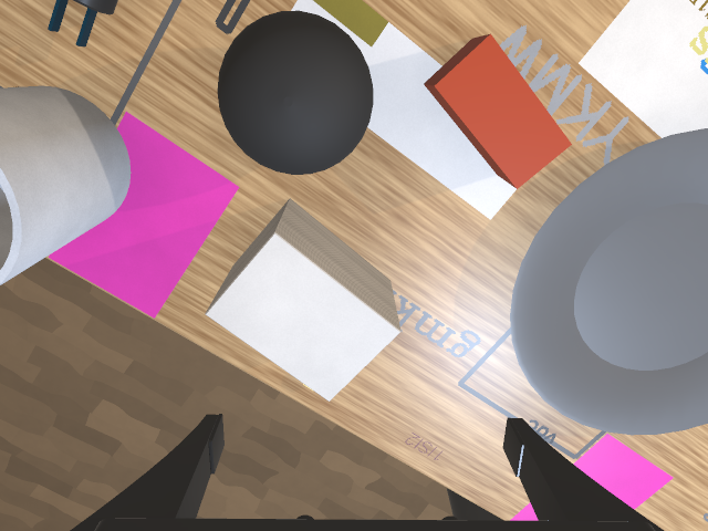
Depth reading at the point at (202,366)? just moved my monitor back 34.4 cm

Approx. 125 cm.

